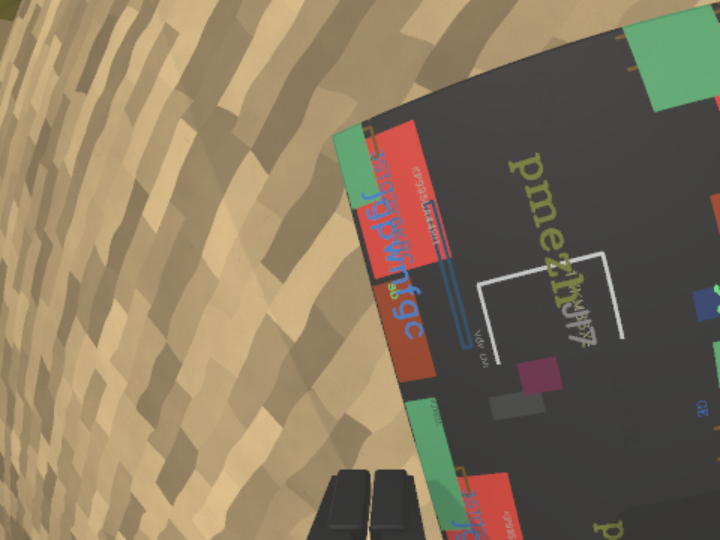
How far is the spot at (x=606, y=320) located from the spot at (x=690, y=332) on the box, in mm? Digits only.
17
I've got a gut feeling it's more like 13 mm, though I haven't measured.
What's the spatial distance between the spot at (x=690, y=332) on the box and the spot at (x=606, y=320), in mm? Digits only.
17
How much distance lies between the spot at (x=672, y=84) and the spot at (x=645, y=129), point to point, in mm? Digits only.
11
